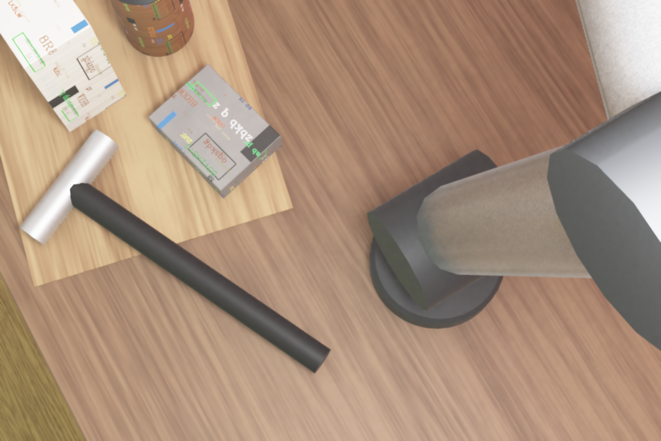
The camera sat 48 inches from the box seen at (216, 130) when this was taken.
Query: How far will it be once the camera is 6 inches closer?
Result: 42 inches.
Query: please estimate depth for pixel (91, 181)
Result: Approx. 48.2 inches.
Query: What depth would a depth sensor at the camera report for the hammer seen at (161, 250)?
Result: Approx. 46.9 inches.
